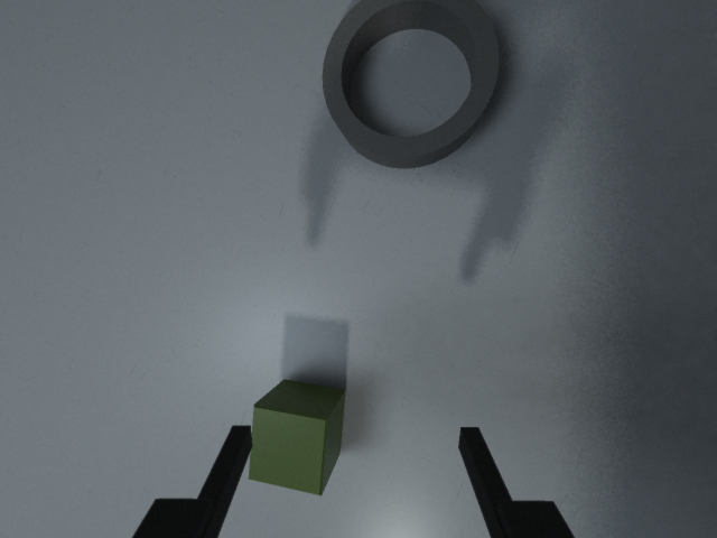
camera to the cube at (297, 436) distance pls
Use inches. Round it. 7 inches
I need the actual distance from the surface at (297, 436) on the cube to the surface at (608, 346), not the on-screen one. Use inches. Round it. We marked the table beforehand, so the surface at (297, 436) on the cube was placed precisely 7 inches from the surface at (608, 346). 7 inches
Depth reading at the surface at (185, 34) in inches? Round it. 9 inches
